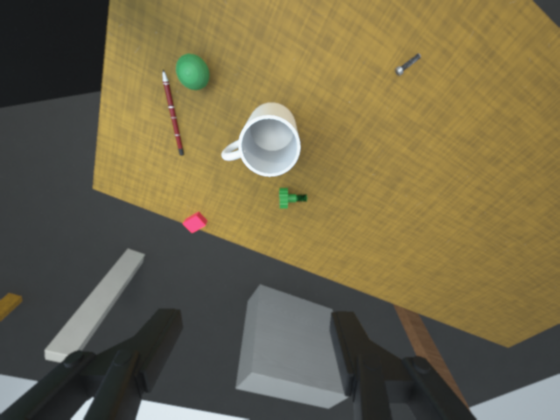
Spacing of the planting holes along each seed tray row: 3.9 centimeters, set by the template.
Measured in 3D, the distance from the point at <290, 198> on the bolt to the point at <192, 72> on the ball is 23.3 centimeters.
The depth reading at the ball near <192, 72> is 29.3 centimeters.
